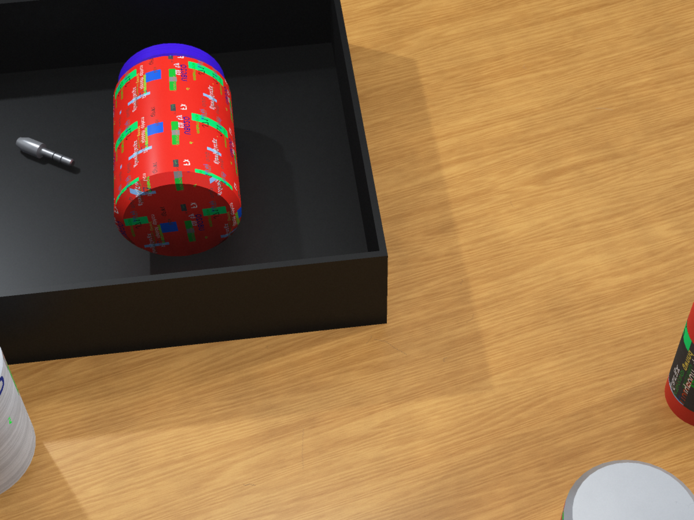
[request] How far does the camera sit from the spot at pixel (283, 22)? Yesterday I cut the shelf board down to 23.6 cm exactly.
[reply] Approximately 101.7 cm.
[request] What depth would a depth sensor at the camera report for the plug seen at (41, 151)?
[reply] Approximately 95.2 cm.
